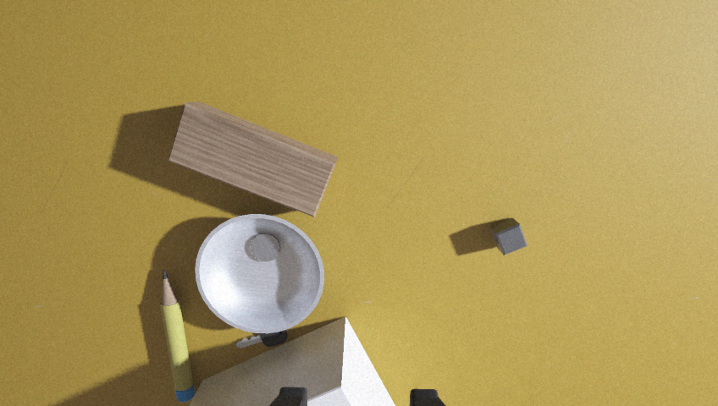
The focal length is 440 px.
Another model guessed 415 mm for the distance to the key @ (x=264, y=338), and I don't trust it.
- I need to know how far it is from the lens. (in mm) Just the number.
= 354
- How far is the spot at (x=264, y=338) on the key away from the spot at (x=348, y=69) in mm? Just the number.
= 218
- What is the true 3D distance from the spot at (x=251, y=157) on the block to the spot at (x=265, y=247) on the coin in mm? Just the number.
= 75
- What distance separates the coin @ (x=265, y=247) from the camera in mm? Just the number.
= 330
